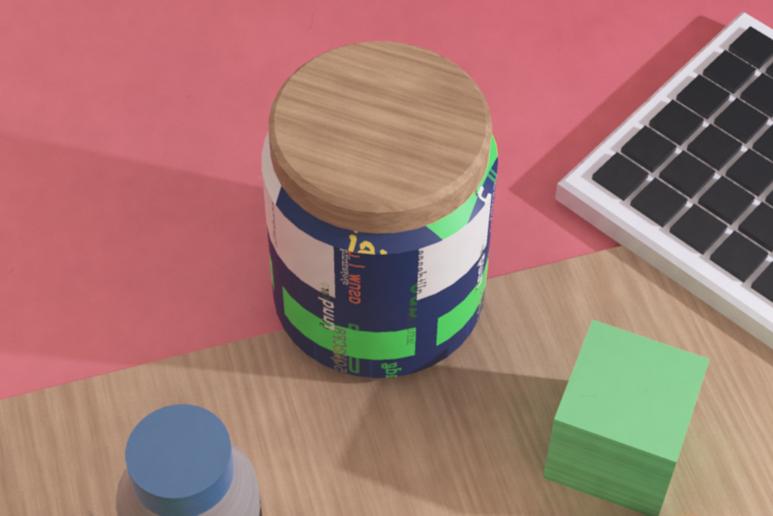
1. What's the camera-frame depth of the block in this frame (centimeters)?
50.7 cm
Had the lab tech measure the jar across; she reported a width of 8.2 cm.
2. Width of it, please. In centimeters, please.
8.2 cm
